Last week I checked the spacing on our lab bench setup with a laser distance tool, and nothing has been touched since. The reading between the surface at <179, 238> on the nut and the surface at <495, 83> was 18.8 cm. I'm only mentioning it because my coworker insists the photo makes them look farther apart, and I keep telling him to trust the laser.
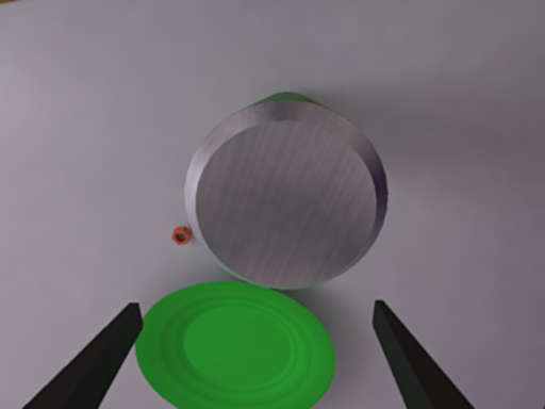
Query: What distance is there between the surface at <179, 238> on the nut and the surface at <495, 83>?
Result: 18.8 cm
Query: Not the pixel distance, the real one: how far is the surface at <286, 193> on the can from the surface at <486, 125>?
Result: 14.5 cm
